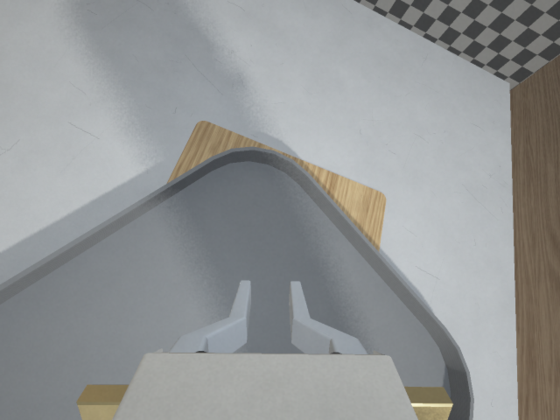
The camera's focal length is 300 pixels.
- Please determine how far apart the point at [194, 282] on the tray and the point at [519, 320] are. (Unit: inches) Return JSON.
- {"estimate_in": 50.8}
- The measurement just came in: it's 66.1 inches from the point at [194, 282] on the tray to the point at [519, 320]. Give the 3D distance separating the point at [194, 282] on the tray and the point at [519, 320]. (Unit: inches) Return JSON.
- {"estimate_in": 66.1}
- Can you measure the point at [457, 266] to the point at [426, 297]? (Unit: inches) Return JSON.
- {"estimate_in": 3}
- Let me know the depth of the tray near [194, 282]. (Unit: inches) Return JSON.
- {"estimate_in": 12.8}
